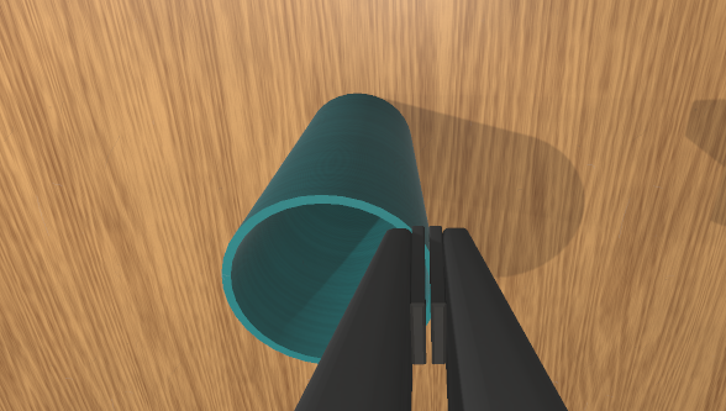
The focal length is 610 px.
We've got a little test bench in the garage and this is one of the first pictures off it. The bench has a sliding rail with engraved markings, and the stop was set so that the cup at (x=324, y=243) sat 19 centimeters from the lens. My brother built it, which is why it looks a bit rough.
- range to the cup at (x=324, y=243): 19 centimeters
